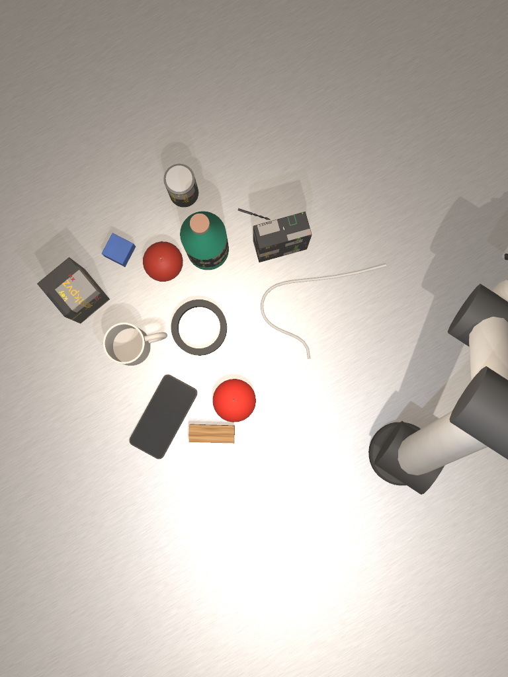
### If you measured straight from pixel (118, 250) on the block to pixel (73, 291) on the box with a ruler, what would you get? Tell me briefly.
Estimated: 0.16 m.

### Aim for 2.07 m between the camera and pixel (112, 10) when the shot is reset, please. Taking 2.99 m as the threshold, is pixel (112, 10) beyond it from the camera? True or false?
false

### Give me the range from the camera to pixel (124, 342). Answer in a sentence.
Pixel (124, 342) sits about 1.99 m away.

